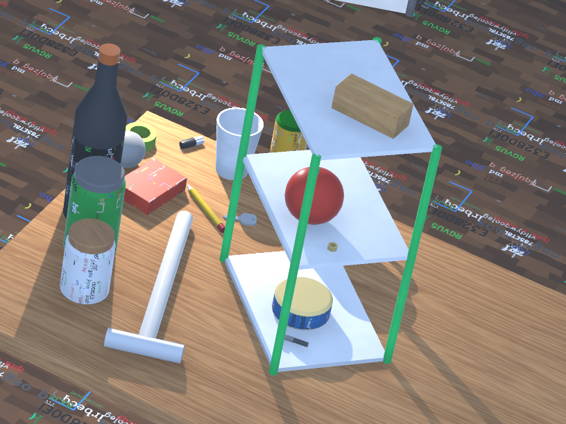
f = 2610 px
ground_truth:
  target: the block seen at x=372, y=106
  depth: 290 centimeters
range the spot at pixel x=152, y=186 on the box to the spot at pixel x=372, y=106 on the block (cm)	46
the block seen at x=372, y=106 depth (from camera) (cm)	290
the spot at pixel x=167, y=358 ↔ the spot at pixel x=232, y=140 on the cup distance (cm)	37
